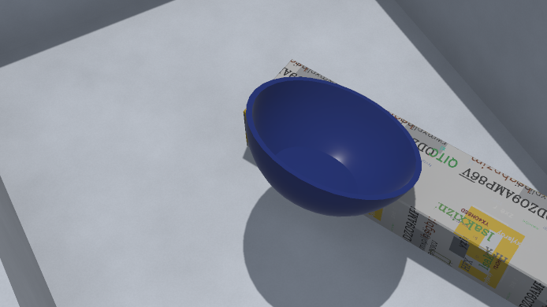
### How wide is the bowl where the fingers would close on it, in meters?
about 0.085 metres

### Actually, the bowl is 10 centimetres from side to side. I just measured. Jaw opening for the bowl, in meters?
0.1 metres

